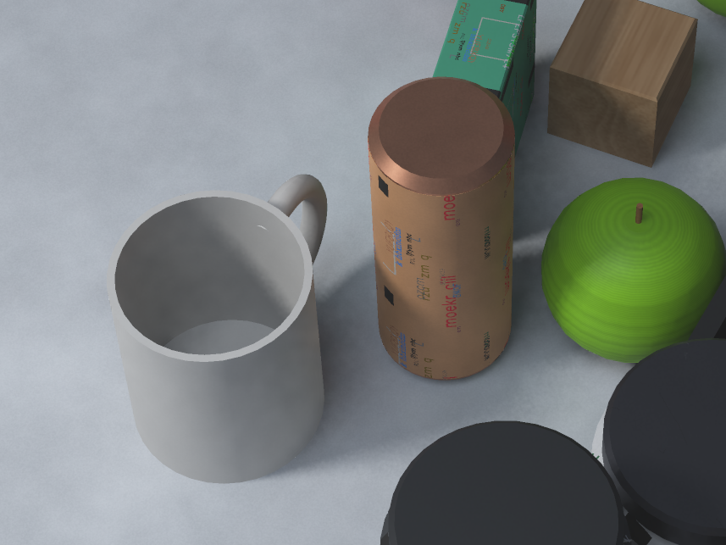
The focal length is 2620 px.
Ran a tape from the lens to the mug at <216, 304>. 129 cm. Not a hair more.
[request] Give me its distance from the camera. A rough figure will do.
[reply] 129 cm
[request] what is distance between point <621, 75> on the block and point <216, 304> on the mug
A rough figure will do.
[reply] 23 cm
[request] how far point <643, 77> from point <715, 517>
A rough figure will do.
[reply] 31 cm
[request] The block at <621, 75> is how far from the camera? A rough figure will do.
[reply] 131 cm
